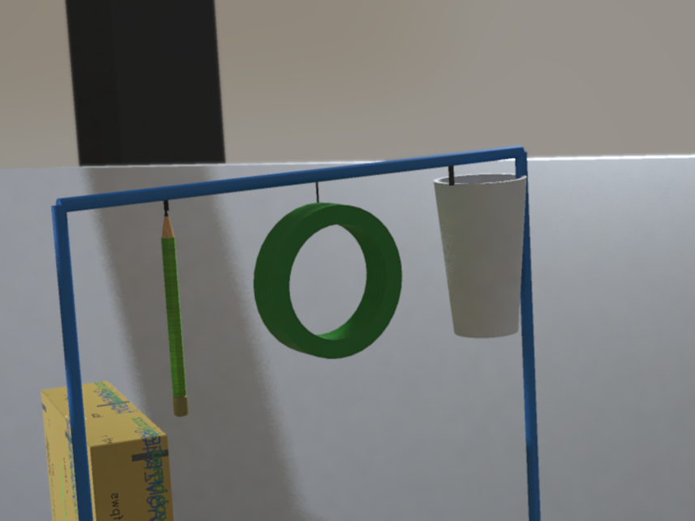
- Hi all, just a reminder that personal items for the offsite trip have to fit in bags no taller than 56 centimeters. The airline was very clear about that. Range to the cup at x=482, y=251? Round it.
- The camera is 105 centimeters from the cup at x=482, y=251.
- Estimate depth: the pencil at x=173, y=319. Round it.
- Maybe 93 centimeters.
